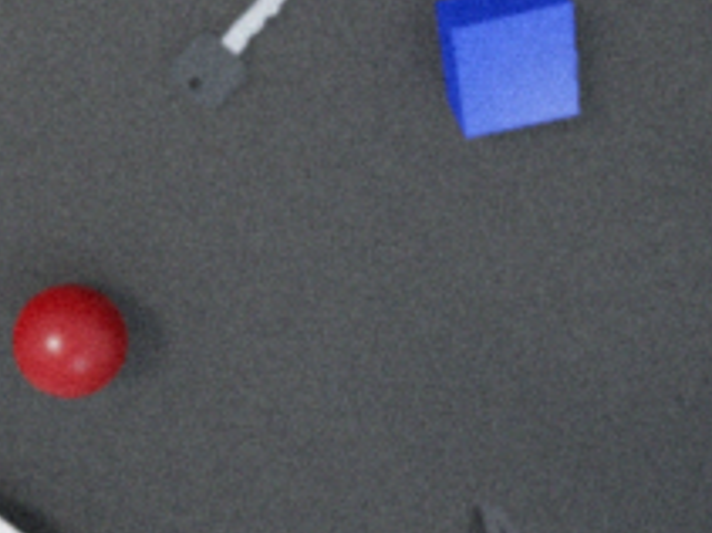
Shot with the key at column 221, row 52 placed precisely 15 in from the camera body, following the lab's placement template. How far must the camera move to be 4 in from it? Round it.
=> 11 in
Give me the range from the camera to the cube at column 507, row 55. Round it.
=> 14 in
